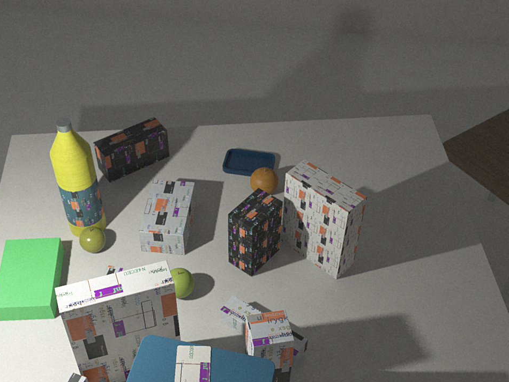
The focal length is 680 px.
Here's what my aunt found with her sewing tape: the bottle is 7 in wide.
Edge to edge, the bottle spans 7 in.
